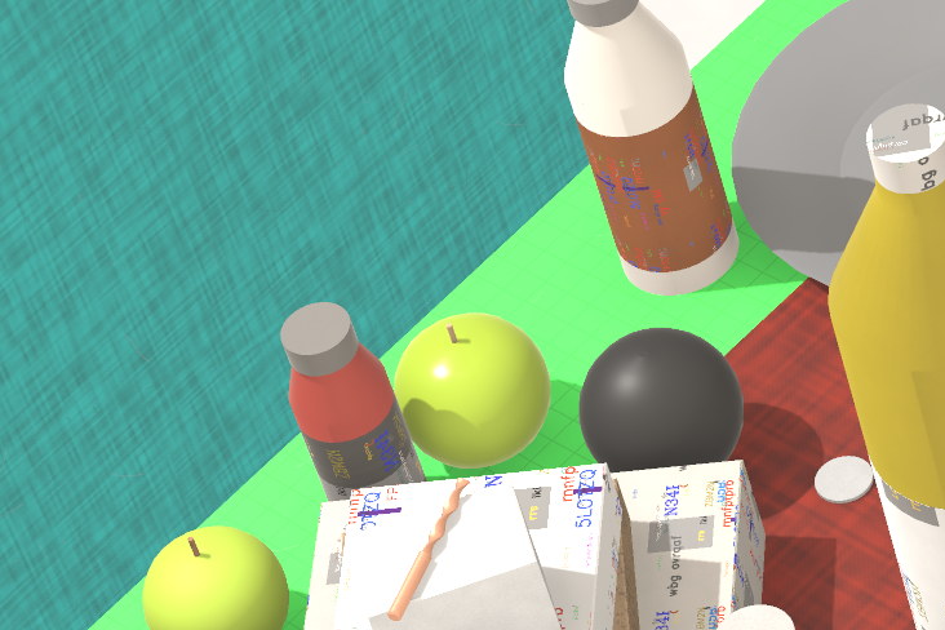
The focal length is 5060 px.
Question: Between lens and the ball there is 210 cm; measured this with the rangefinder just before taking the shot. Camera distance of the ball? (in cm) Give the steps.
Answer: Distance from the camera = 210.0 cm (your figure)
No estimate is needed, so the answer is 210.0 cm.
